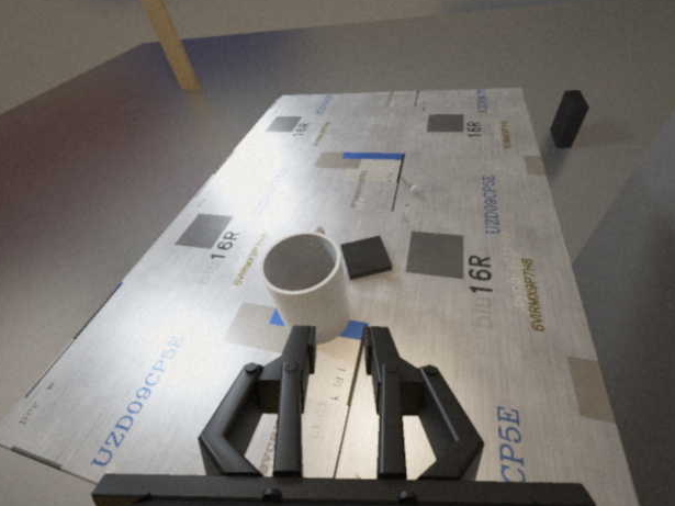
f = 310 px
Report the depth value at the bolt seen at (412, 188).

45.5 centimeters.

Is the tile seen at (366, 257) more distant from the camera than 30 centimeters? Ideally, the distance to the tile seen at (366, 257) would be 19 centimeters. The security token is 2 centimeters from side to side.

Yep.

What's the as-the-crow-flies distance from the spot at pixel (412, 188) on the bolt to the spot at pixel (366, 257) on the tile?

14.6 centimeters.

